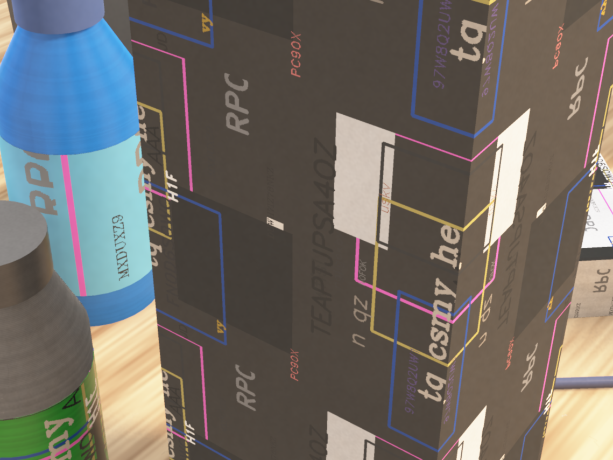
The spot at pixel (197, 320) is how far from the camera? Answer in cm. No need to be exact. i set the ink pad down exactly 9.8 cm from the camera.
approx. 25 cm
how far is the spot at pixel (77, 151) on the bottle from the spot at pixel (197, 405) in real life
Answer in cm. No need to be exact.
approx. 13 cm
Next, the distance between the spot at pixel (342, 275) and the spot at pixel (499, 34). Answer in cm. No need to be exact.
approx. 6 cm
